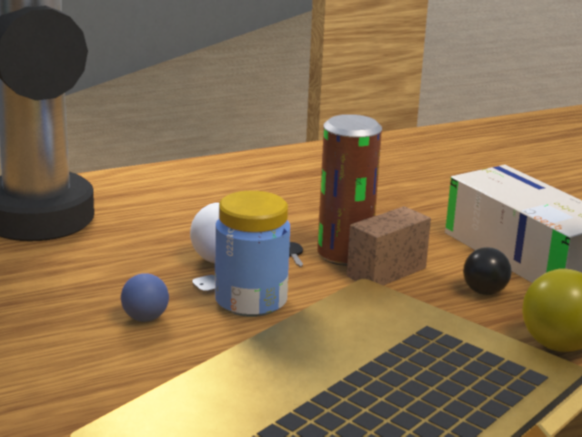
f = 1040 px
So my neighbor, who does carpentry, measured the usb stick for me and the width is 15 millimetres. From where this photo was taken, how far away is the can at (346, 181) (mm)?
about 939 millimetres
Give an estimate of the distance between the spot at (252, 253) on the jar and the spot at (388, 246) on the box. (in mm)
about 142 millimetres
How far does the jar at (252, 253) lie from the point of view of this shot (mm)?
about 851 millimetres
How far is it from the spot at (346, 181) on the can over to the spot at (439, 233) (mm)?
about 159 millimetres
